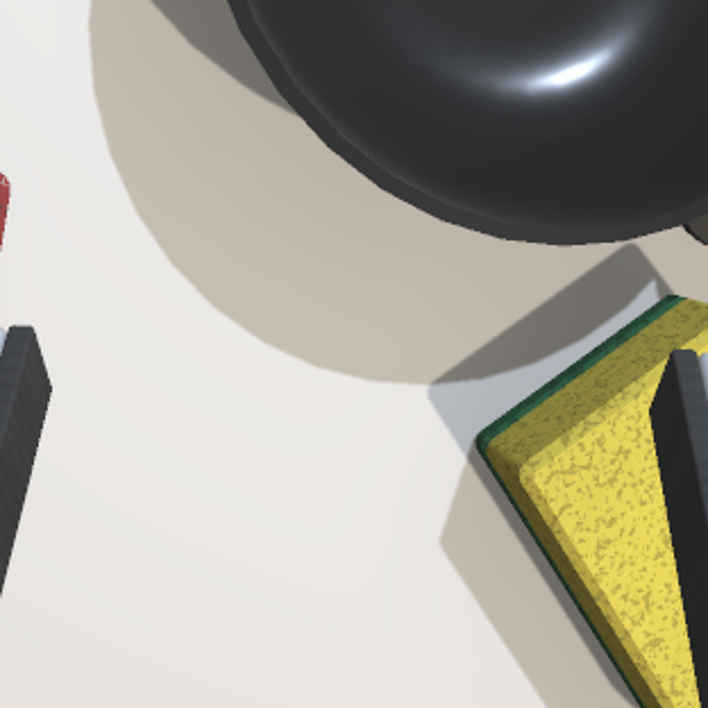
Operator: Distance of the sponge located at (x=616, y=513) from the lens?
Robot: Approximately 232 mm.
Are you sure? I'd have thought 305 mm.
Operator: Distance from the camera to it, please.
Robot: Approximately 232 mm.
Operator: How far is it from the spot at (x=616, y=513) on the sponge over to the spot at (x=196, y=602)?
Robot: Approximately 89 mm.
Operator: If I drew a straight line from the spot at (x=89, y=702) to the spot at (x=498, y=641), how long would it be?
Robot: Approximately 90 mm.
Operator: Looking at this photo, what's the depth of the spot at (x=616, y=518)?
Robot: Approximately 232 mm.
